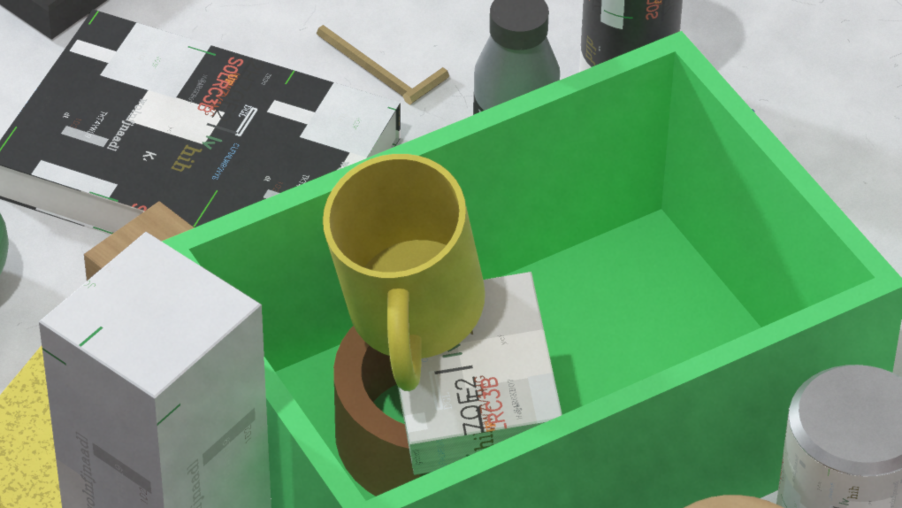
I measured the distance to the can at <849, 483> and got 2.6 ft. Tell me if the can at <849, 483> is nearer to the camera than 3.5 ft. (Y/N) Y
